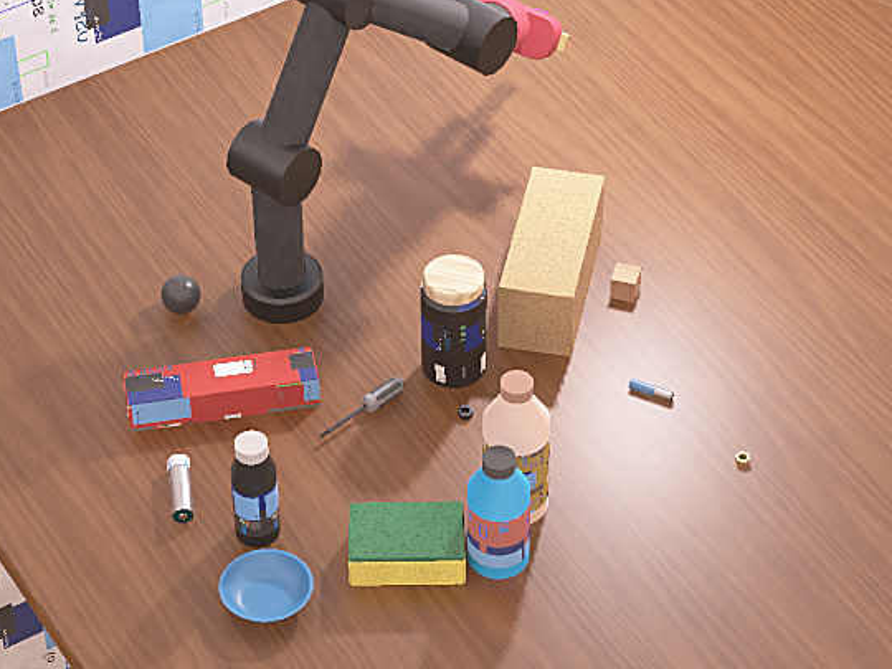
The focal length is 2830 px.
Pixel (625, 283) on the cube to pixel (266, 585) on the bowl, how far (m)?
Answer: 0.51m
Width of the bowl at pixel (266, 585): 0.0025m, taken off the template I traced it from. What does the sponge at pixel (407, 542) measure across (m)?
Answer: 0.1m
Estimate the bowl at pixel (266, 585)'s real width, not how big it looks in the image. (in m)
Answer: 0.0025m can't be right. It looks like about 0.08m.
